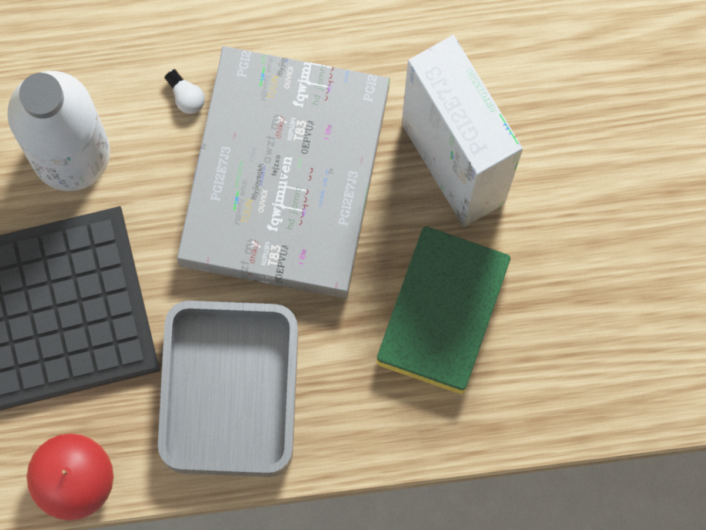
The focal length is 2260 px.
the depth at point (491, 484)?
roughly 8.1 ft
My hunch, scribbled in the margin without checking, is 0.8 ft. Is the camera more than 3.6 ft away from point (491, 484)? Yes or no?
yes
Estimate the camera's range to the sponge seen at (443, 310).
roughly 5.6 ft
